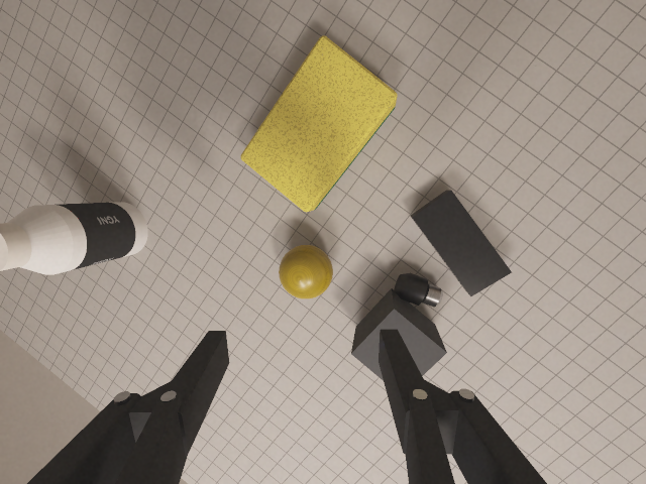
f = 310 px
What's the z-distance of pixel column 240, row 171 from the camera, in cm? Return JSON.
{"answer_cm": 26.2}
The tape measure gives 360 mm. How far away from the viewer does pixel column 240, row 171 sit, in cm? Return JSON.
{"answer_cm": 36}
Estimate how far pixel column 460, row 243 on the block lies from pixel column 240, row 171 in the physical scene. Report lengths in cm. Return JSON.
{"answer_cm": 25.5}
